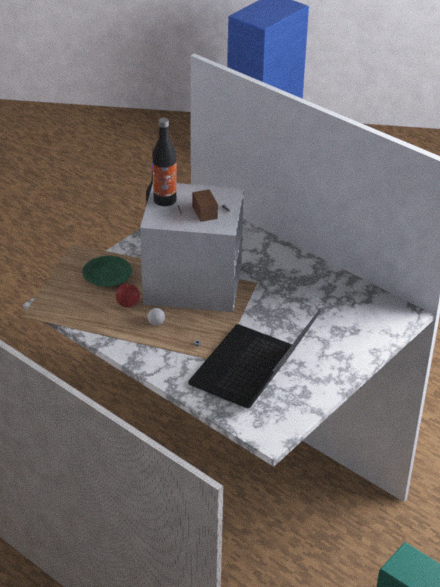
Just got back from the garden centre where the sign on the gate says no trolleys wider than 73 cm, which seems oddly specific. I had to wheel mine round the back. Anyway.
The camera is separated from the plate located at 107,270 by 401 cm.
